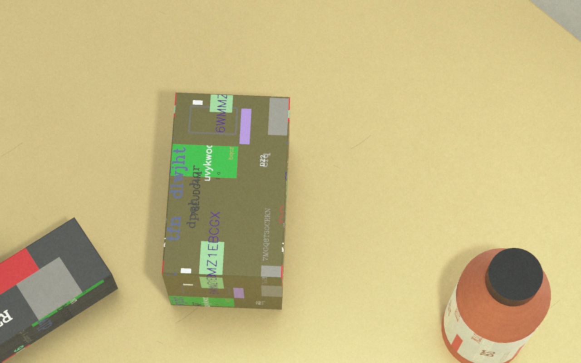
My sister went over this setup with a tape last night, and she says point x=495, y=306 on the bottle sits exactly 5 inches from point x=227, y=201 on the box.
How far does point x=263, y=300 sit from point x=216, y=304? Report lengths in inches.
Straight line: 1 inch.
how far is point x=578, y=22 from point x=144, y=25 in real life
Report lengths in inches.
I get 10 inches.
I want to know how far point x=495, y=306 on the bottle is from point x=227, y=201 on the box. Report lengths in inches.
No need to estimate: it's 5 inches.
